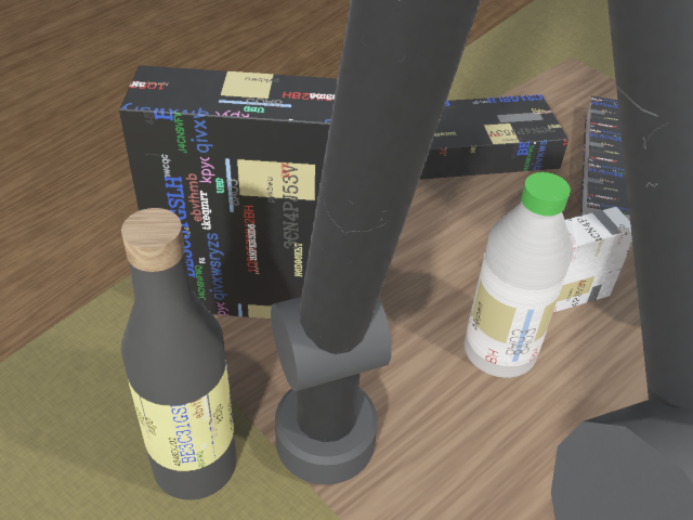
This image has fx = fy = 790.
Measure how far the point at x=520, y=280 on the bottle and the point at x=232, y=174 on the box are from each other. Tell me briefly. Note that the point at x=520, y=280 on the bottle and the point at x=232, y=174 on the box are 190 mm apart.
190 mm
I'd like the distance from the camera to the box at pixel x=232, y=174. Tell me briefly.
489 mm from the camera.
